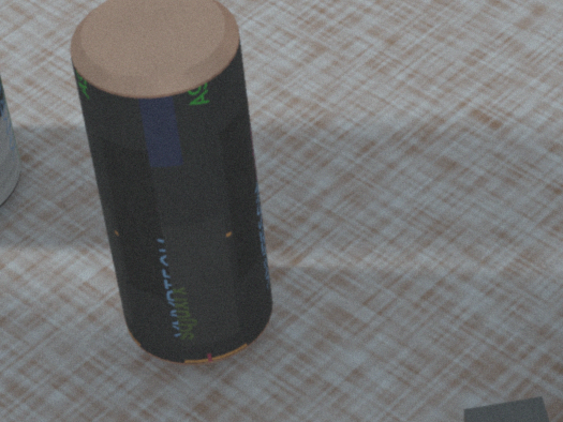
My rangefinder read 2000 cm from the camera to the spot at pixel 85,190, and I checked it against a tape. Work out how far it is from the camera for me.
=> About 76.3 cm, going by the photo. Is 2000 cm a typo?
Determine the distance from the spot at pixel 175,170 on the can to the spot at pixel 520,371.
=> 14.7 cm.
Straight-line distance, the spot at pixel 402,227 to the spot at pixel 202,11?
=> 15 cm.
